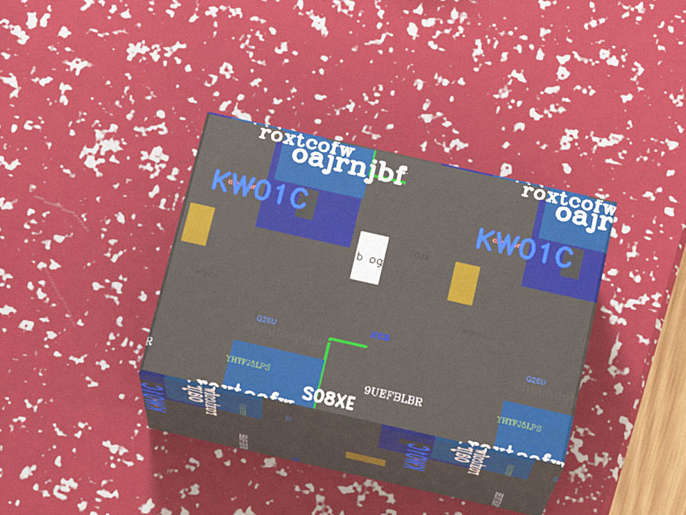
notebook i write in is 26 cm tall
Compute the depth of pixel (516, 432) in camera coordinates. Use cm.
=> 58 cm
